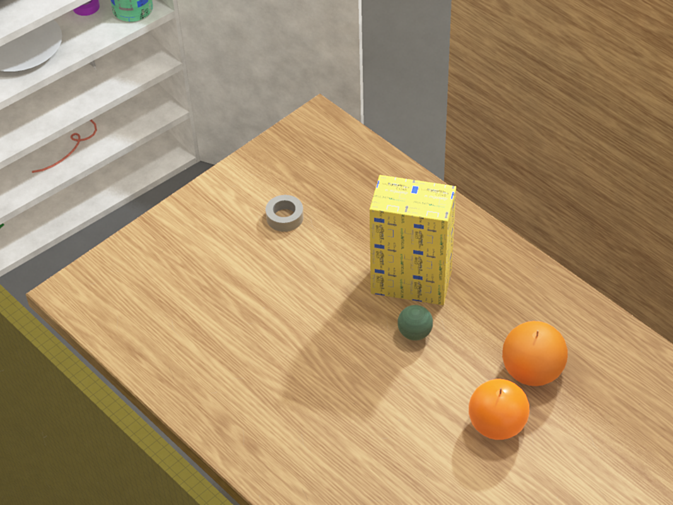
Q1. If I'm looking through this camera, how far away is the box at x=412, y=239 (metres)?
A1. About 1.86 m

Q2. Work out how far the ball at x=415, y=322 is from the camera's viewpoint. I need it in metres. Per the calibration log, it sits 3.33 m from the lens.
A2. 3.33 m

